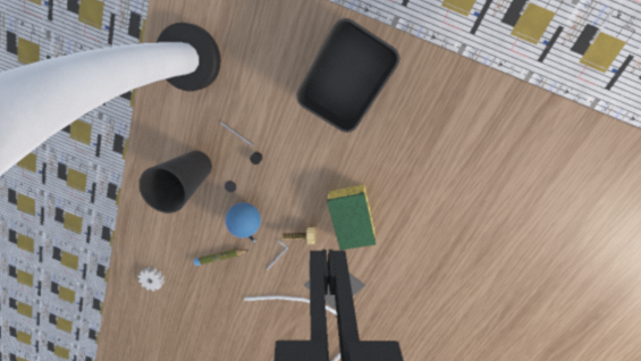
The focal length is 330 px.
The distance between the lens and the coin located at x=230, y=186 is 54 cm.
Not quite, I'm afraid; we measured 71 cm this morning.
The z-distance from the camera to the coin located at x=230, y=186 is 71 cm.
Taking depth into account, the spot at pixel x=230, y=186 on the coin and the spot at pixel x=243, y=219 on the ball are 9 cm apart.
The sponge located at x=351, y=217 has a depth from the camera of 66 cm.
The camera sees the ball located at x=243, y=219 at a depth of 66 cm.
